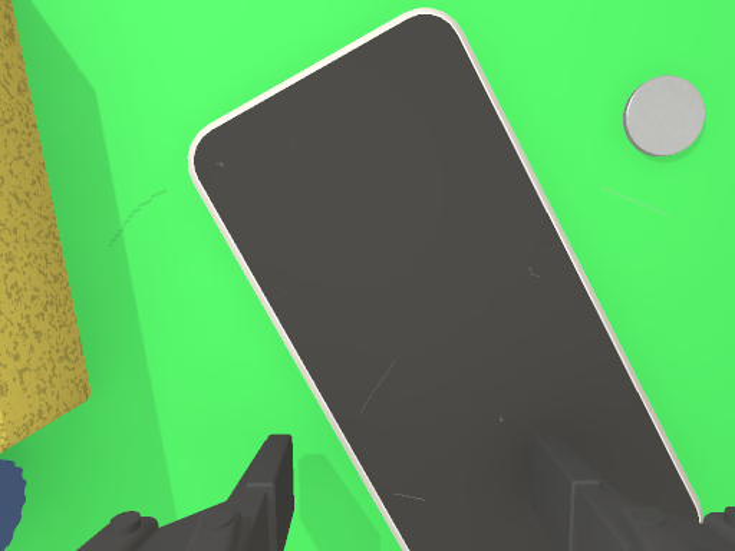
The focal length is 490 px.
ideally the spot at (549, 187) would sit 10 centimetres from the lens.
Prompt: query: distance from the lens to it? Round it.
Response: The distance from the camera to the spot at (549, 187) is 12 centimetres.

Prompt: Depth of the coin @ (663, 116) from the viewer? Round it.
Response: Along the camera's viewing axis, the coin @ (663, 116) is 12 centimetres out.

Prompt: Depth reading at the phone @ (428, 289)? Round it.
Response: Along the camera's viewing axis, the phone @ (428, 289) is 11 centimetres out.

